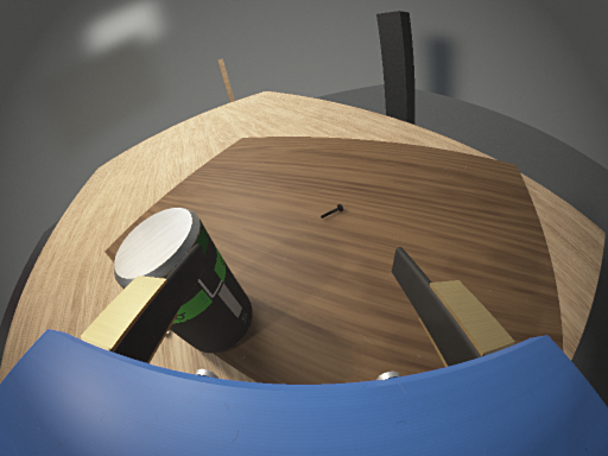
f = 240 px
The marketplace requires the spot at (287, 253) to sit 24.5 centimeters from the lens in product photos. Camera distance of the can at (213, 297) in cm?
14.9 centimetres
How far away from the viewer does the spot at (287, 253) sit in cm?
25.8 centimetres
